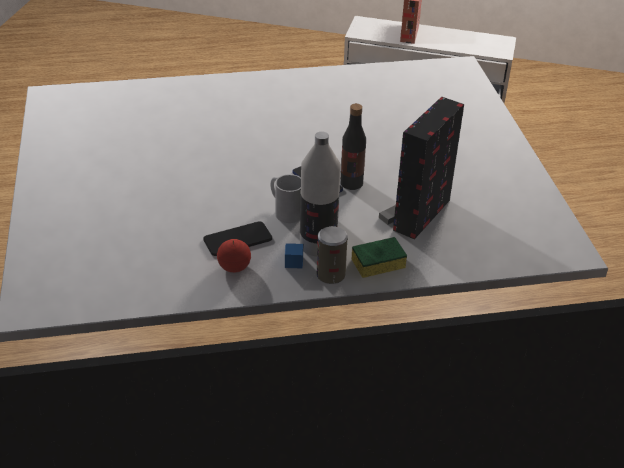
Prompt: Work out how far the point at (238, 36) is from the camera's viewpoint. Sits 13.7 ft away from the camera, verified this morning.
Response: The camera is 13.7 ft from the point at (238, 36).

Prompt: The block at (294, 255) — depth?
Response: 5.8 ft from the camera.

